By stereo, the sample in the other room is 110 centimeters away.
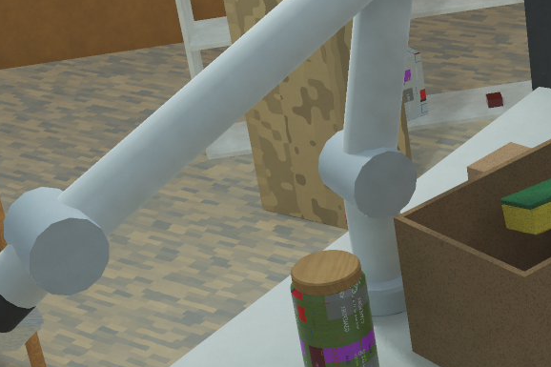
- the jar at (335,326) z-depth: 159 centimeters
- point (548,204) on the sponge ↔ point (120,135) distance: 248 centimeters
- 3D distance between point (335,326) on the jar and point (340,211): 175 centimeters
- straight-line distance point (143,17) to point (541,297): 316 centimeters
